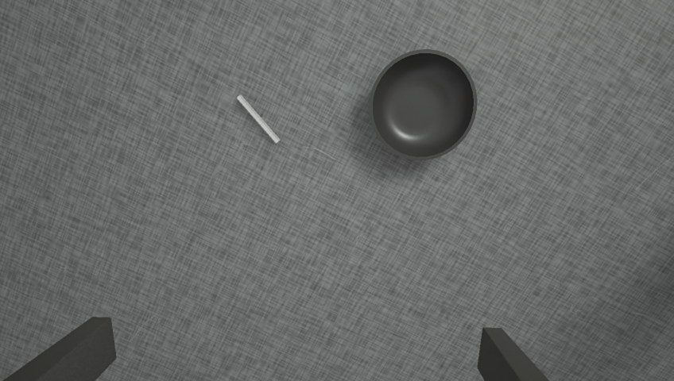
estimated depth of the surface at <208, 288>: 13.1 inches
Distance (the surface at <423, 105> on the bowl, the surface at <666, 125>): 9.1 inches
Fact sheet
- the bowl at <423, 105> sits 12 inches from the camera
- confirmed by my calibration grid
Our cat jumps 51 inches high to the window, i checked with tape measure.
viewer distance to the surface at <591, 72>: 11.9 inches
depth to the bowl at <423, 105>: 12 inches
